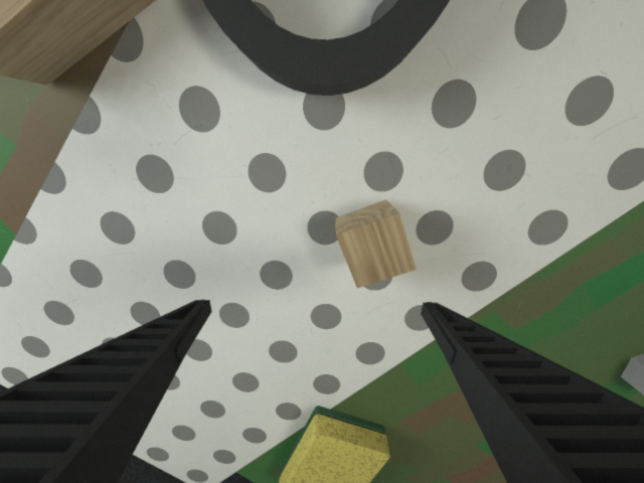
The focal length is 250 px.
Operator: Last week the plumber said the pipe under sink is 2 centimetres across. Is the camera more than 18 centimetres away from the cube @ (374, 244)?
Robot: No
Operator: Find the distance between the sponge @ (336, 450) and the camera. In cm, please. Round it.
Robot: About 19 centimetres
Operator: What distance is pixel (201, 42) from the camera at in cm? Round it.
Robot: About 12 centimetres
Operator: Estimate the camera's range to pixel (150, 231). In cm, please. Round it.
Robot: About 16 centimetres
